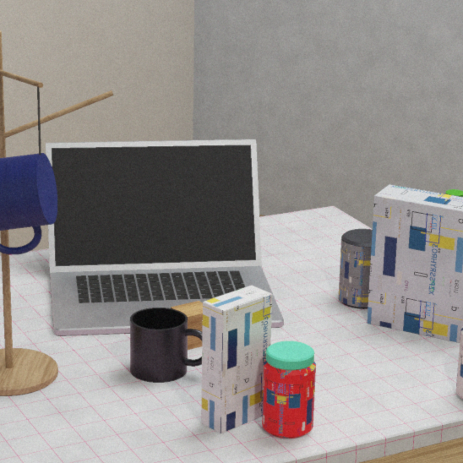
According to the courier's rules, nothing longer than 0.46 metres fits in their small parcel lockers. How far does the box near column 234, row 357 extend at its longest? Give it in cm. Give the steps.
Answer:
Distance from the camera ≈ 196.8 cm
Edges: (234, 428), (237, 290)
Span in pixels = sqrt((237 - 234)^2 + (428 - 290)^2) = 138 px
Focal length ≈ 1520 px
Actual span = distance from the camera * span in pixels / focal length = 196.8 * 138 / 1520 = 17.9 cm
